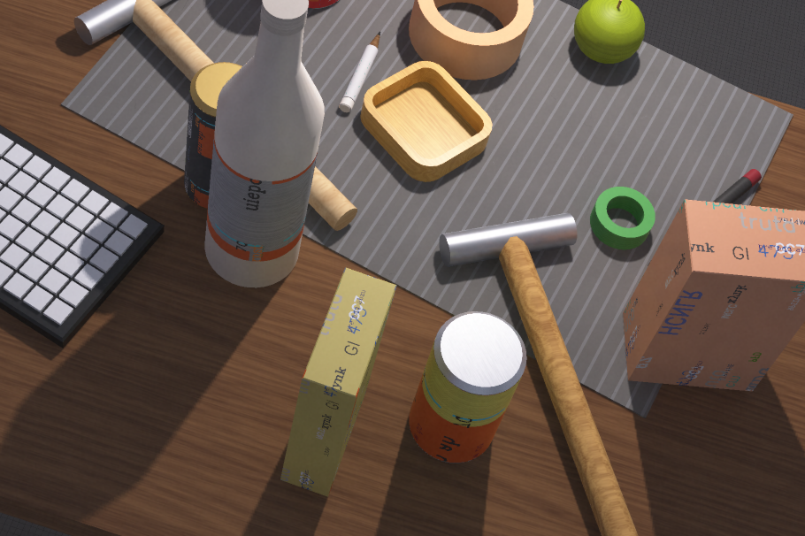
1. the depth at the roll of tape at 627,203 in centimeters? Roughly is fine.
around 132 cm
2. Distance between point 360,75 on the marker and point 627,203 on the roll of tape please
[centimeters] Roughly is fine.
around 25 cm
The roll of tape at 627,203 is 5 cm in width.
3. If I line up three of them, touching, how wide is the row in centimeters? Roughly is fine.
15 cm
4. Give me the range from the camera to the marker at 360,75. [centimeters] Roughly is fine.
around 136 cm
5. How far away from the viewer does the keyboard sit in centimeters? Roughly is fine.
around 124 cm
